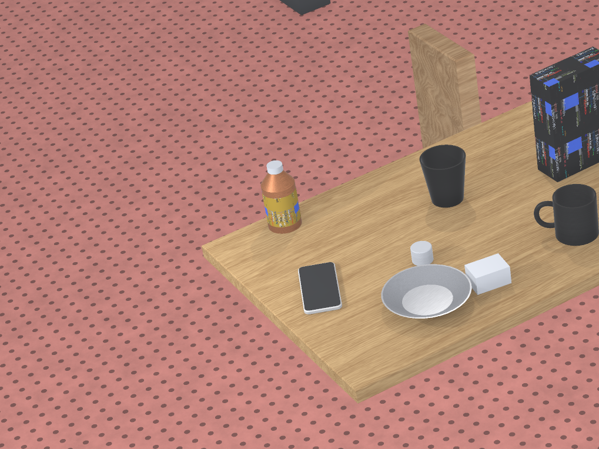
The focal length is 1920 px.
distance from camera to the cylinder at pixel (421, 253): 3.53 meters
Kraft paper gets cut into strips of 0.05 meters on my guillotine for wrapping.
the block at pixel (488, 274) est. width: 0.07 meters
